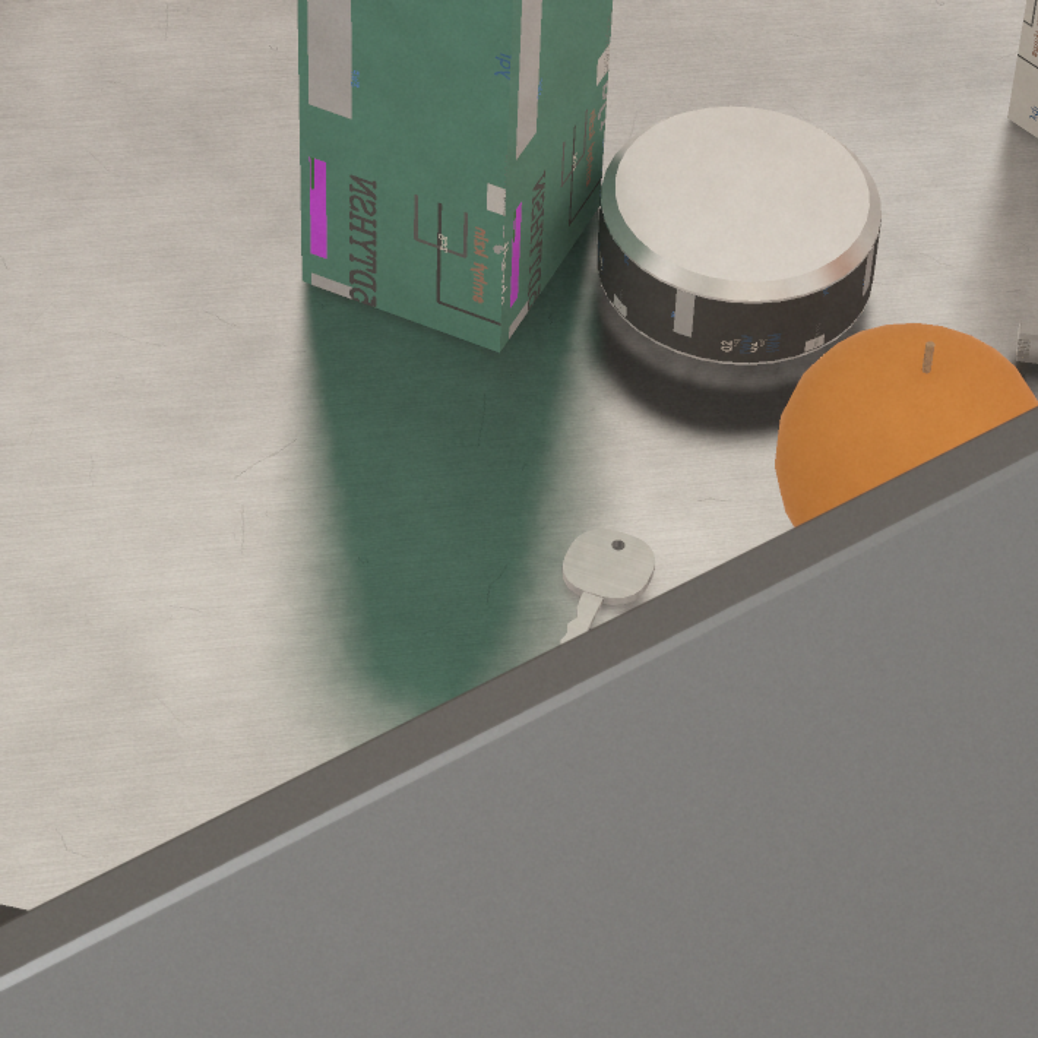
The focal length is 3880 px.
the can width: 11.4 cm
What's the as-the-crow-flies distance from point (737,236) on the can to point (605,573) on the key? Straight line: 16.2 cm.
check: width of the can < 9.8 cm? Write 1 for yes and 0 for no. 0
